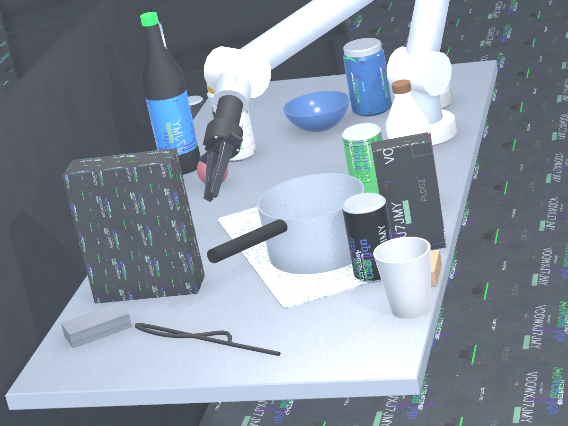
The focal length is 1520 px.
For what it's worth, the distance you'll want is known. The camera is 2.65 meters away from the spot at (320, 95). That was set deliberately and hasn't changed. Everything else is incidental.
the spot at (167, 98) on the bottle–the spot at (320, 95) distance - 0.31 meters
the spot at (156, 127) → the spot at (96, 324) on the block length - 0.55 meters
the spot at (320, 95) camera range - 2.65 meters
